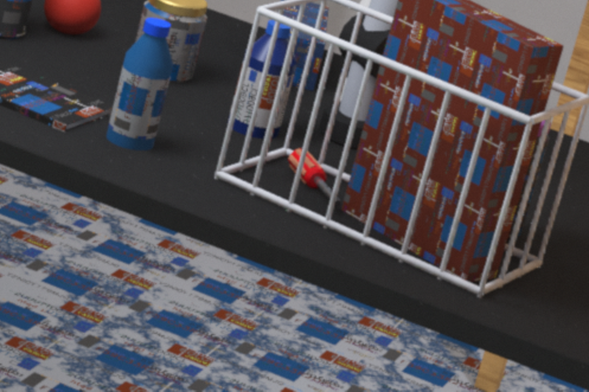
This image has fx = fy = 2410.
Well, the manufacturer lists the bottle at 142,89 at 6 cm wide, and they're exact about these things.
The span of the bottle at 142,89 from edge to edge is 6 cm.
